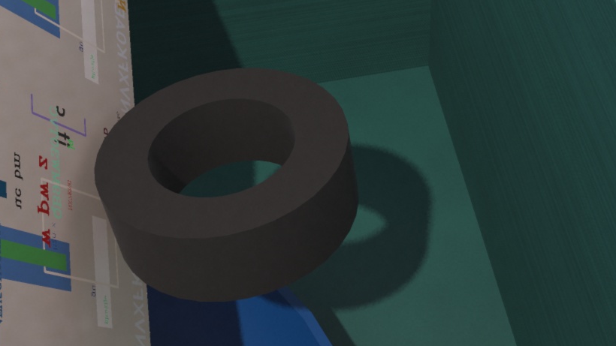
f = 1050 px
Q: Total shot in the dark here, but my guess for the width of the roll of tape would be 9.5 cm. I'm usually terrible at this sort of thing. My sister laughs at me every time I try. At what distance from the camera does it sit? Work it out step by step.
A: Physical size ≈ 5.2 cm
Edges: (110, 224), (350, 145)
Size in the image = √((350 − 110)² + (224 − 145)²) = 253 px
Depth = focal length × physical size ÷ size in the image = 1050 × 5.2 ÷ 253 = 21.6 cm
